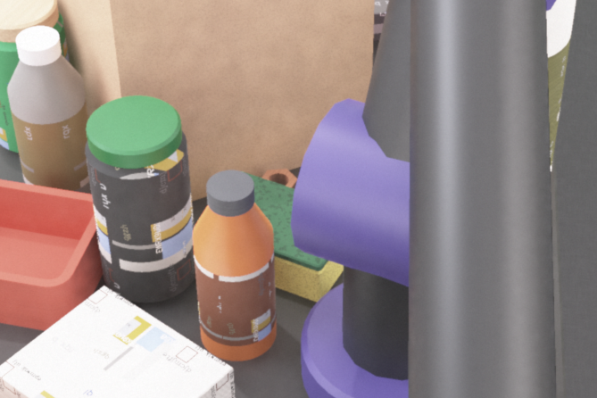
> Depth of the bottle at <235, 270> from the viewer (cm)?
88.5
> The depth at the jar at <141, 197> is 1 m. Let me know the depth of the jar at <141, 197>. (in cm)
100
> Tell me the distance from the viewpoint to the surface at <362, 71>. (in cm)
116.4
